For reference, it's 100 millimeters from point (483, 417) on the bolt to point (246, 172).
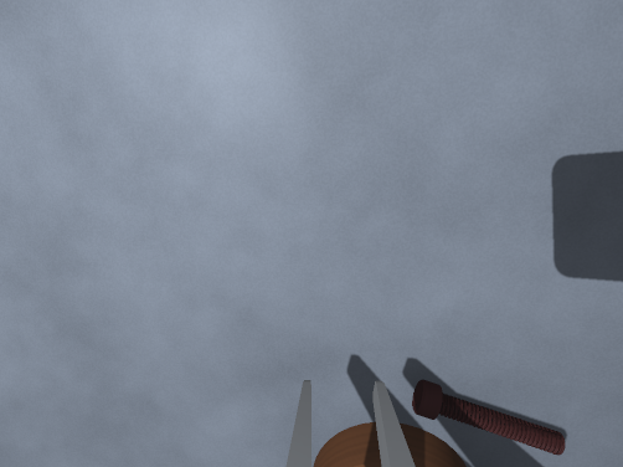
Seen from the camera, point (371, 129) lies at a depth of 102 millimeters.
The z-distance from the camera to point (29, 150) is 119 millimeters.
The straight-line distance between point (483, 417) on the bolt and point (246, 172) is 100 millimeters.
